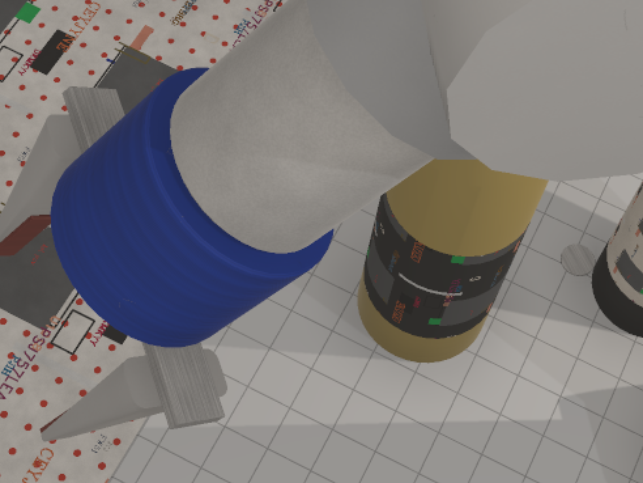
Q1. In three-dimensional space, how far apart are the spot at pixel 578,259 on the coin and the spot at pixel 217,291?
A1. Around 56.2 centimeters.

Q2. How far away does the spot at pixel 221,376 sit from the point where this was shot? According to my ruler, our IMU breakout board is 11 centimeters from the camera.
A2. I'd say 47.2 centimeters.

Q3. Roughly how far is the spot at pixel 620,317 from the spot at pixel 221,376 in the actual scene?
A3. Estimated: 49.9 centimeters.

